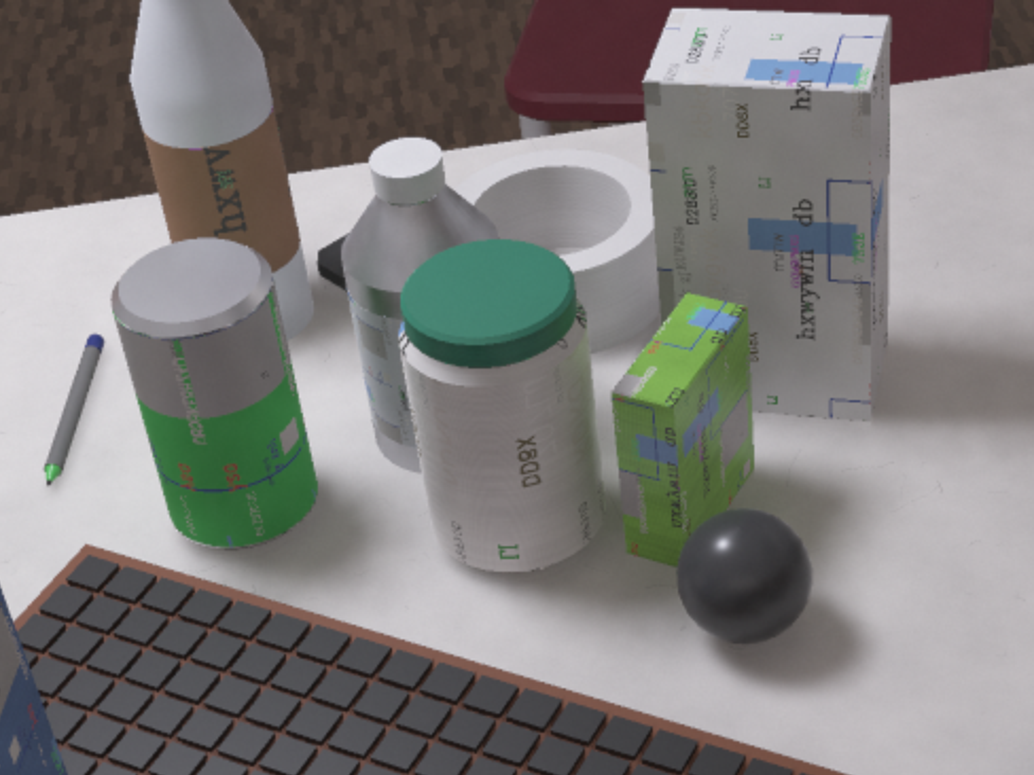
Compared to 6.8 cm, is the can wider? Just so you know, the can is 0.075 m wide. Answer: Yes
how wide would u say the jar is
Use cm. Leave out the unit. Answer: 8.4
